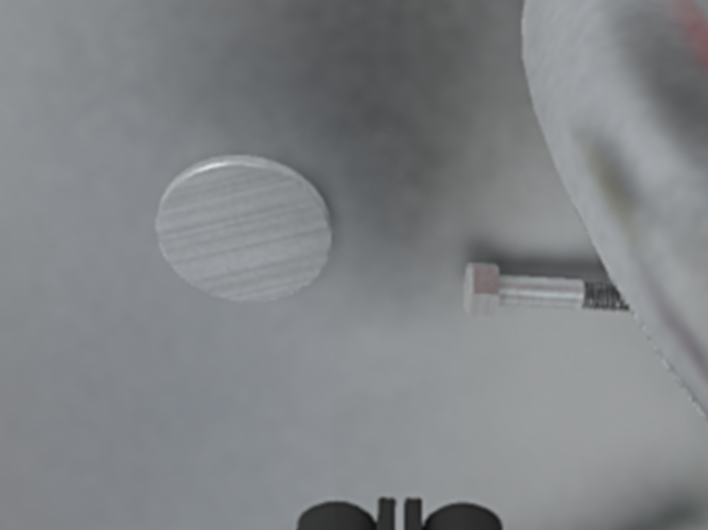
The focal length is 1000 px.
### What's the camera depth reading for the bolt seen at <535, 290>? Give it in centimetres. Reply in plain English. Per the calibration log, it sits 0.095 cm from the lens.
0.095 cm can't be right. It looks like about 12.6 cm.

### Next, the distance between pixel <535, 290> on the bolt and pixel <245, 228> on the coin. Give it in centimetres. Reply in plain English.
Estimated: 3.7 cm.

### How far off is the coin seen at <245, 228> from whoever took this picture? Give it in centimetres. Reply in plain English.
Depth: 12.4 cm.

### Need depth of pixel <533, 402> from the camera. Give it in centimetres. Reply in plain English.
I'd say 14.5 cm.

